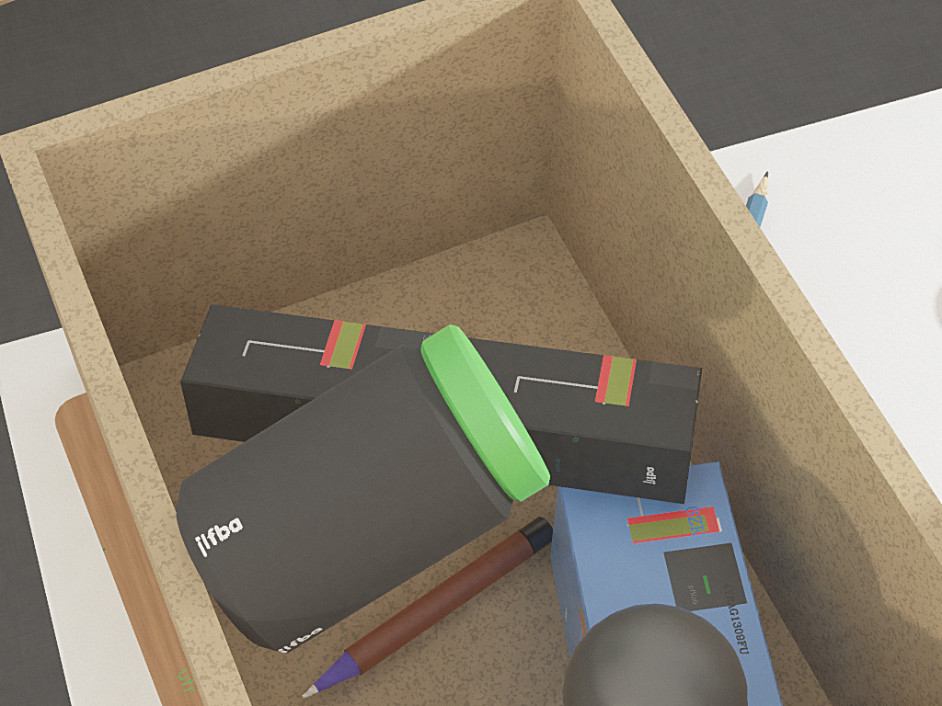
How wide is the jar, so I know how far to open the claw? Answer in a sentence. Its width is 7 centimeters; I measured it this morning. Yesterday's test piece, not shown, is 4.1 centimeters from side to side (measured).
The jar measures 7 centimeters across.

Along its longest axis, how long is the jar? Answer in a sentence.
Along its longest axis, the jar measures 11.9 centimeters.

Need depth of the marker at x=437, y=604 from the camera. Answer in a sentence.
In camera coordinates, the marker at x=437, y=604 has a depth of 74.2 centimeters.

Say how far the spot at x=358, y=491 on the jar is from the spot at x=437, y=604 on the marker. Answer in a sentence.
Measured point to point, the spot at x=358, y=491 on the jar and the spot at x=437, y=604 on the marker are 18.6 centimeters apart.

